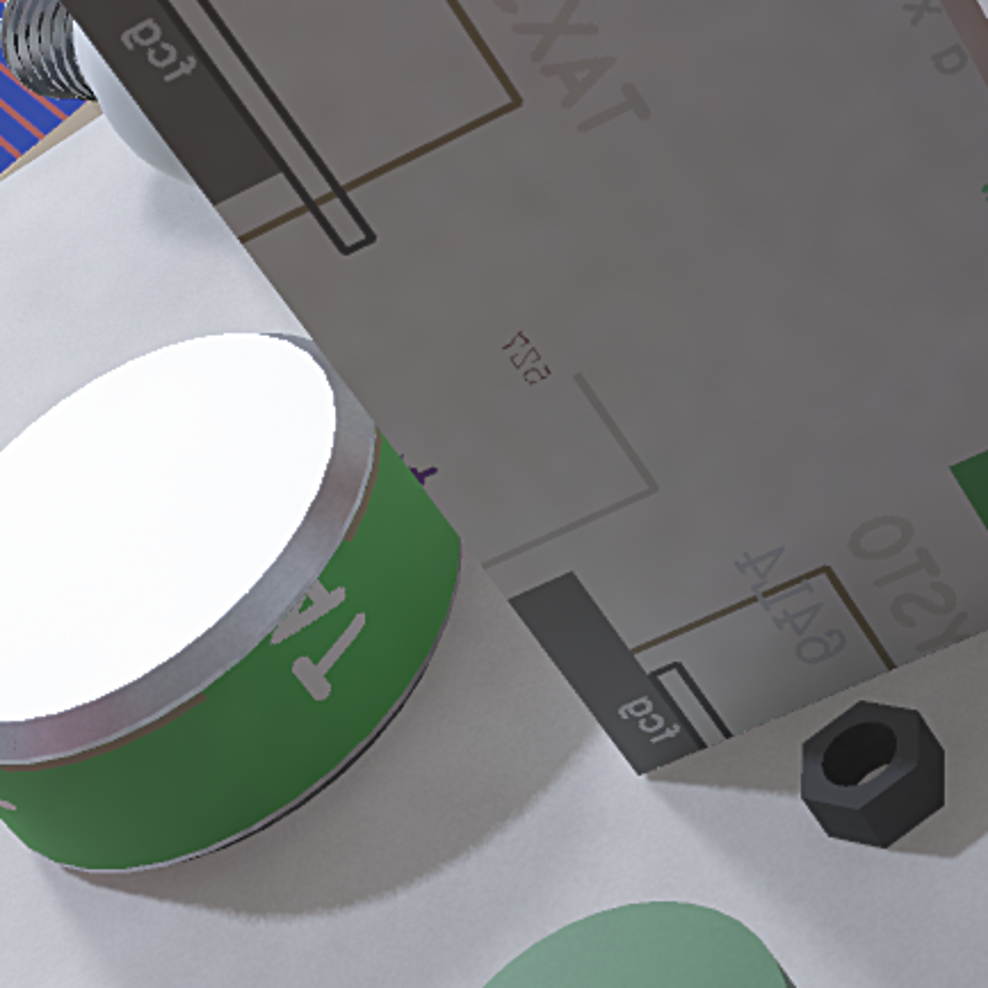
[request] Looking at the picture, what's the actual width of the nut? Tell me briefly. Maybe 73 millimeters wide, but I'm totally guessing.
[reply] Just about 18 millimeters.
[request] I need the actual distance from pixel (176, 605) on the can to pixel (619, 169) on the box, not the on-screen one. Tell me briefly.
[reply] 116 millimeters
